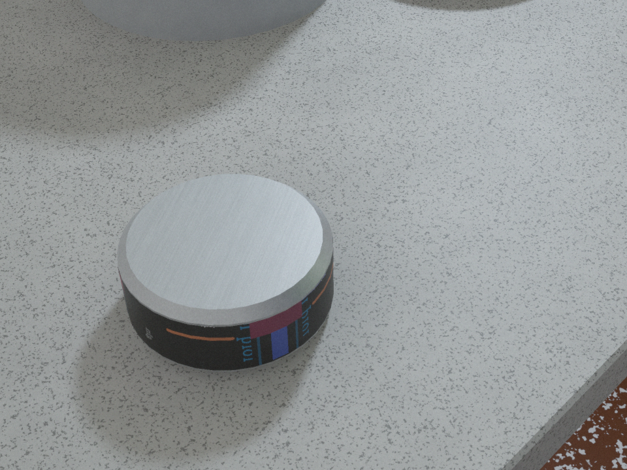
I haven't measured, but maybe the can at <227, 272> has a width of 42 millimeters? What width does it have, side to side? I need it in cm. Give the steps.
Distance: about 37.9 cm
Endpoints: (119, 275), (333, 270)
Size in the image = sqrt((333 - 119)^2 + (275 - 270)^2) = 214 px
Focal length: about 990 px
Actual size = distance * size in the image / focal length = 37.9 * 214 / 990 = 8.2 cm
